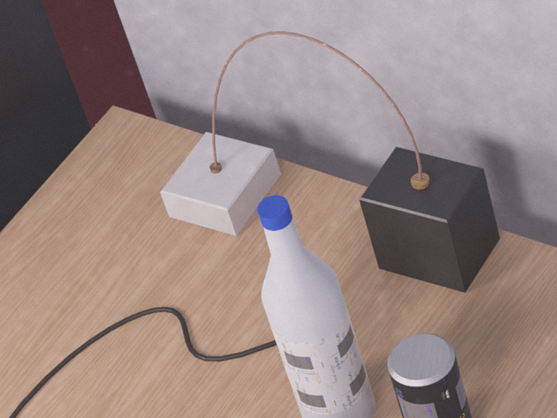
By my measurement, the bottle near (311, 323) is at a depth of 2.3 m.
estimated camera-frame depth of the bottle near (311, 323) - 2.3 m.
